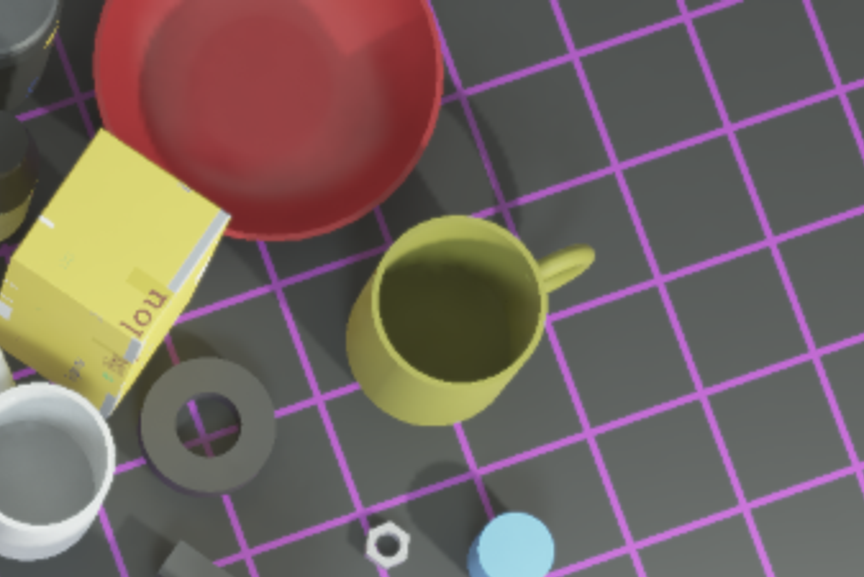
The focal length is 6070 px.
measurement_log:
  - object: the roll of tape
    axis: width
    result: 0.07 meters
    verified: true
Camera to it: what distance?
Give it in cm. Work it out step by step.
Actual size ≈ 7.0 cm (as stated)
Edges: (158, 476), (256, 378)
Size in the image = √((256 − 158)² + (476 − 378)²) = 139 px
Depth = focal length × actual size ÷ size in the image = 6070 × 7.0 ÷ 139 = 305.7 cm
